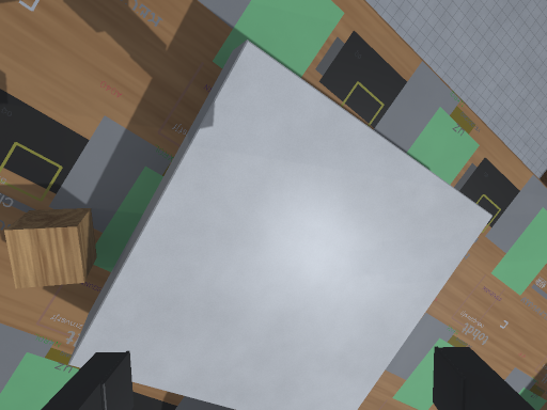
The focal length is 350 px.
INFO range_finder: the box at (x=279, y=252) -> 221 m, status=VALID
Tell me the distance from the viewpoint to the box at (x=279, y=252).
It looks closer to 221 mm, so I'd double-check that 221 m.
